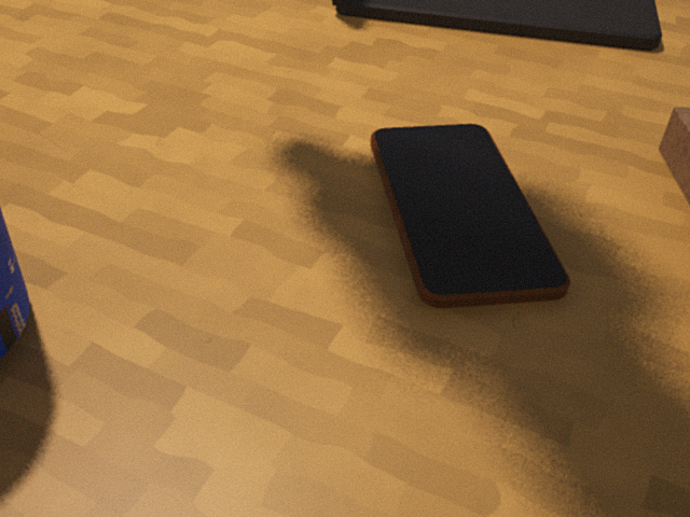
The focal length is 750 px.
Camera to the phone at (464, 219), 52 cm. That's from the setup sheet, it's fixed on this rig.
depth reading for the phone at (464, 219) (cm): 52
